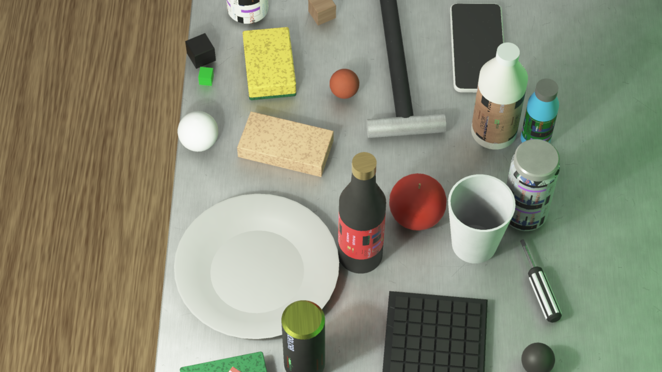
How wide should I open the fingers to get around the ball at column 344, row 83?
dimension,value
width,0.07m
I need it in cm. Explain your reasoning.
True size = 7.0 cm, as given
There's nothing to calculate: the width is 7.0 cm.
